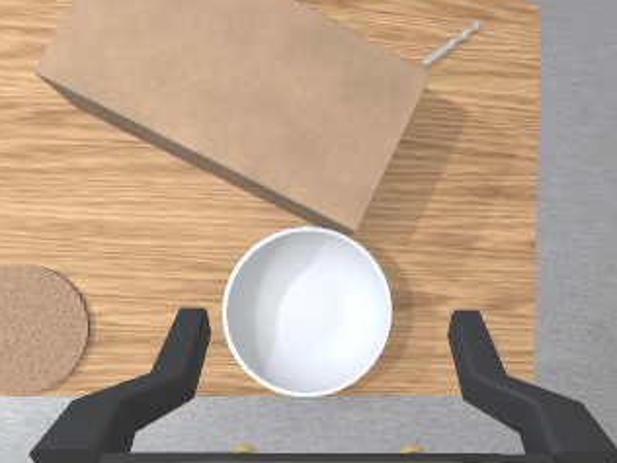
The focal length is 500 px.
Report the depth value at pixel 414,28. approx. 39.6 cm
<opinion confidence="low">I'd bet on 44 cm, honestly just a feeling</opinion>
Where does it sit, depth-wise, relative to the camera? approx. 39.6 cm
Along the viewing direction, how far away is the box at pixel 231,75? approx. 31.6 cm
